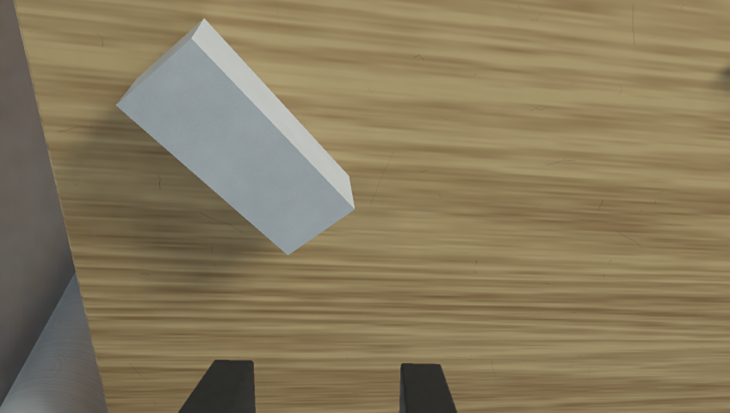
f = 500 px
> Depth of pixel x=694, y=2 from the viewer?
Approx. 9.7in
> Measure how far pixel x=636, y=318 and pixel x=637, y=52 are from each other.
Approx. 8.3in
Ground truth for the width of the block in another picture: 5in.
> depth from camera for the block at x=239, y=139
Approx. 8.8in
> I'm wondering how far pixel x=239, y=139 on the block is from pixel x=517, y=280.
Approx. 8.3in
